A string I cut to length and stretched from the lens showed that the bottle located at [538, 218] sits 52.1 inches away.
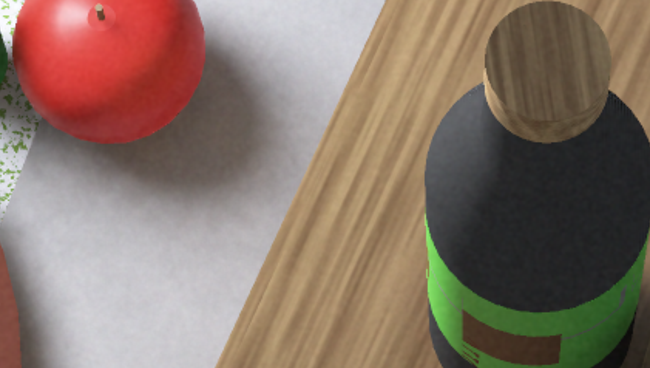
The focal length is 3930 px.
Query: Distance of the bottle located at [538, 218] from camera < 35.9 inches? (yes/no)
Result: No.
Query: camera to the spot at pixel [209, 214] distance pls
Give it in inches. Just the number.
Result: 72.2
